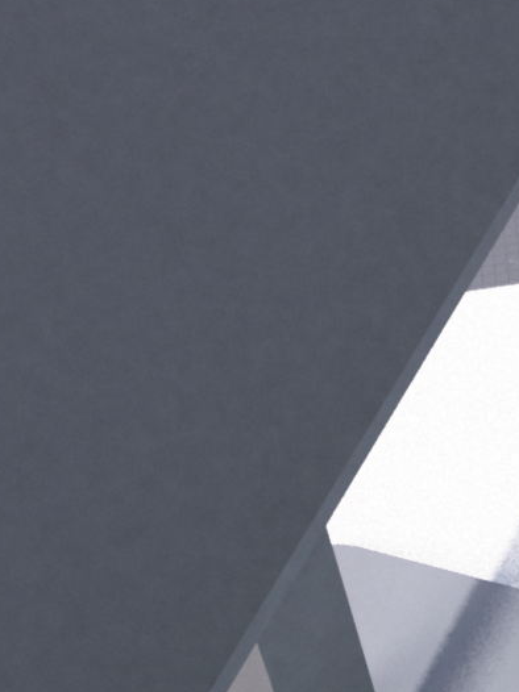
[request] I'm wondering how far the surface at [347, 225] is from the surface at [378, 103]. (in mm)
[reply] approximately 43 millimetres
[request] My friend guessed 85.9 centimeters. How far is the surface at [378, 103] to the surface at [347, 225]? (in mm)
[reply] approximately 43 millimetres
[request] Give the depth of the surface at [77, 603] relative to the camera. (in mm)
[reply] approximately 722 millimetres
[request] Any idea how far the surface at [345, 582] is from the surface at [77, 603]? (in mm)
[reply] approximately 319 millimetres
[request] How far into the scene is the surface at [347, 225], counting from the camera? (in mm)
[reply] approximately 829 millimetres
